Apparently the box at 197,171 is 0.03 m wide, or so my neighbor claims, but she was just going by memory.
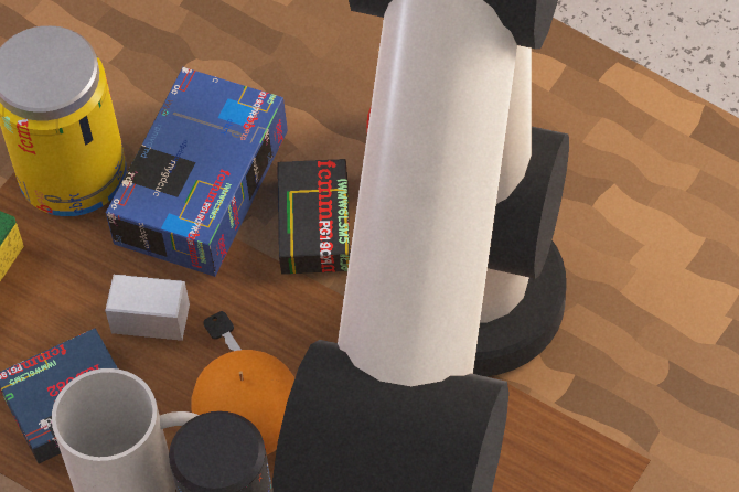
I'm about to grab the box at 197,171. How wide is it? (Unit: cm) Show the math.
Depth ≈ 183.9 cm
Endpoints: (142, 143), (253, 198)
Apparent span = sqrt((253 - 142)^2 + (198 - 143)^2) = 124 px
Focal length ≈ 2370 px
Real span = depth * apparent span / focal length = 183.9 * 124 / 2370 = 9.6 cm
